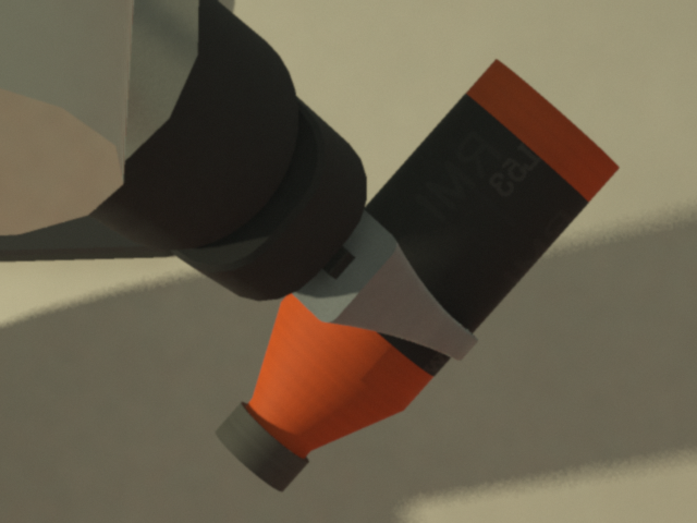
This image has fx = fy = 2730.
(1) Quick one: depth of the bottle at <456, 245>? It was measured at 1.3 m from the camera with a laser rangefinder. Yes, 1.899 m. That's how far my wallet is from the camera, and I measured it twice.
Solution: 1.3 m
